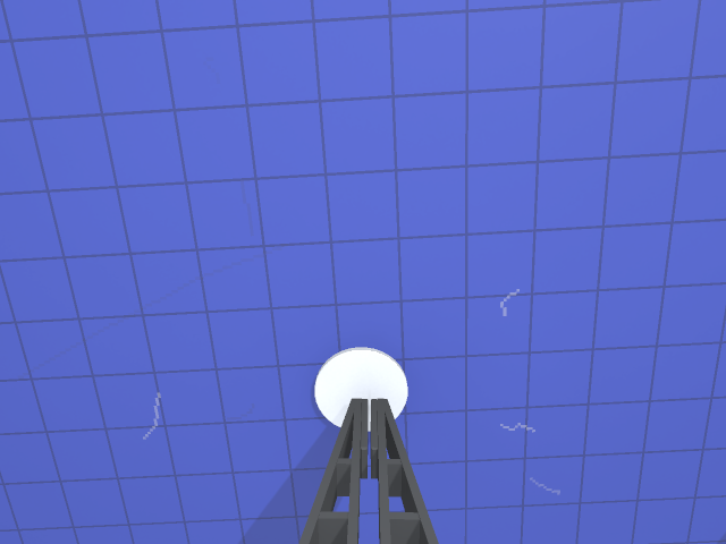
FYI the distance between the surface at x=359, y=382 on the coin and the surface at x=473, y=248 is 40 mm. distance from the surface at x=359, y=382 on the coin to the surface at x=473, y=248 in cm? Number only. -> 4
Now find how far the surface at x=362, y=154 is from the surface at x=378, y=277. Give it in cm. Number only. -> 2.7
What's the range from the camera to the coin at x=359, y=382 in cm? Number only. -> 12.6
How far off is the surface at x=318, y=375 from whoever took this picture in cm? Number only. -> 12.6
